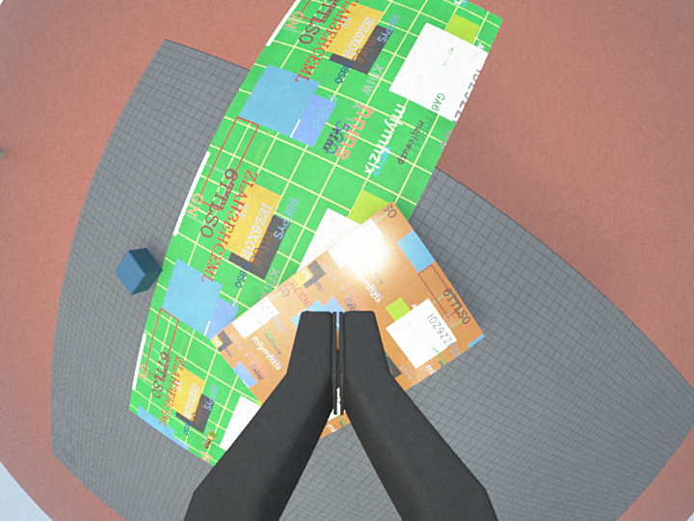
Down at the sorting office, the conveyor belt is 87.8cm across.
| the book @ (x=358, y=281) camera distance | 25.9cm |
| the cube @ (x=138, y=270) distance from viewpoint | 27cm |
